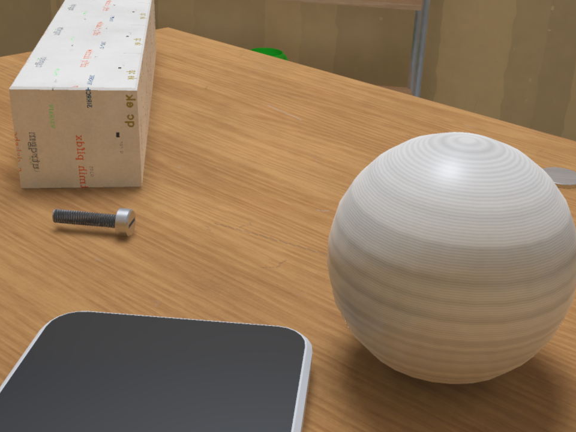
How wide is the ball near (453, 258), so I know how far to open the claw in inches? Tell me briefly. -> Something like 2.4 in.
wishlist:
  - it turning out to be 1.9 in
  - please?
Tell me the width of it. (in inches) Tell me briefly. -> 2.4 in
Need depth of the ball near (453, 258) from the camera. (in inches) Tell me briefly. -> 7 in.
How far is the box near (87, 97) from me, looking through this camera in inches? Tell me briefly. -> About 11.5 in.
